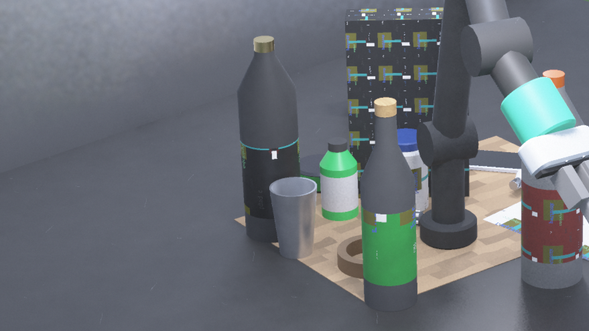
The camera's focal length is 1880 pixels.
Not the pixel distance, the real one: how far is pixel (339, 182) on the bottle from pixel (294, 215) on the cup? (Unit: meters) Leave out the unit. 0.15
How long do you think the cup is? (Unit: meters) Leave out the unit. 0.12
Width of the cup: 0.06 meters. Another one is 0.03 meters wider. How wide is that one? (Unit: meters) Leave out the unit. 0.09
